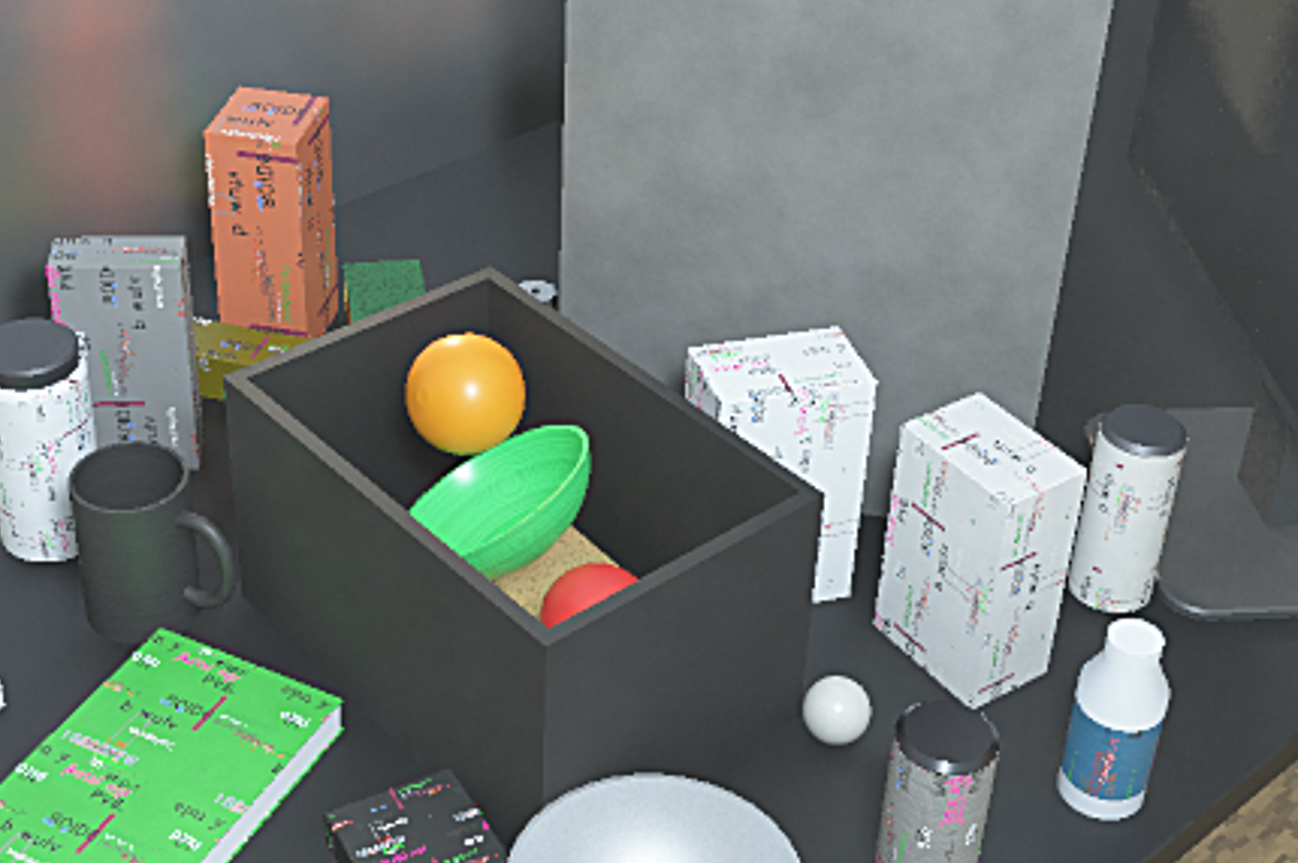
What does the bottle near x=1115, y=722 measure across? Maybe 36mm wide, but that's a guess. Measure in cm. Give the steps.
Depth ≈ 116.0 cm
Edges: (1072, 709), (1161, 728)
Span in the image = √((1161 − 1072)² + (728 − 709)²) = 91 px
Focal length ≈ 2090 px
True span = depth × span in the image / focal length = 116.0 × 91 / 2090 = 5.1 cm
